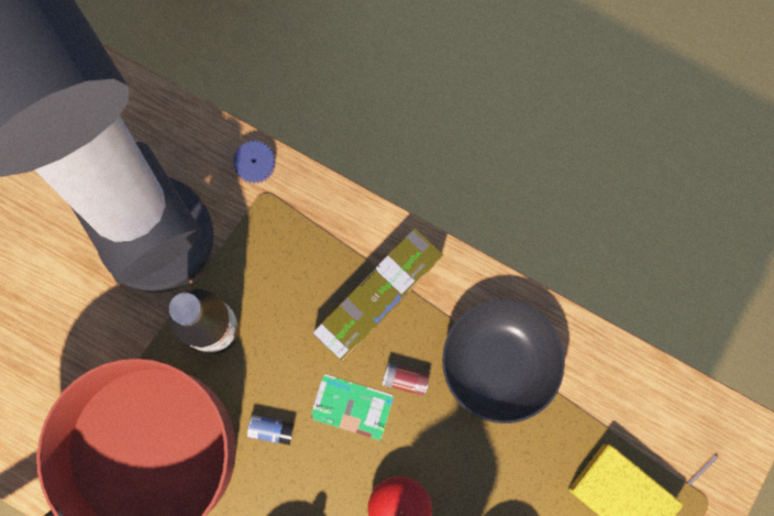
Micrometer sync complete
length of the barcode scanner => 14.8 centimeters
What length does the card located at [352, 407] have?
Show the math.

Distance from the camera ≈ 120.9 cm
Edge pixels: (316, 396), (386, 417)
Size in pixels = √((386 - 316)² + (417 - 396)²) = 73 px
Focal length ≈ 1040 px
Real size = distance from the camera × size in pixels / focal length = 120.9 × 73 / 1040 = 8.5 cm
